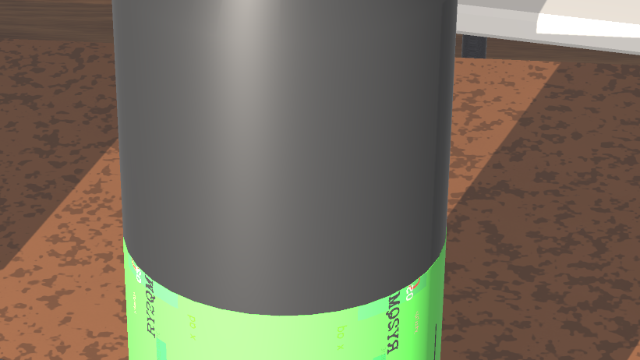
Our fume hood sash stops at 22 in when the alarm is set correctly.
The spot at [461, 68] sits 38.2 in from the camera.
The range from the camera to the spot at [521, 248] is 32.8 in.
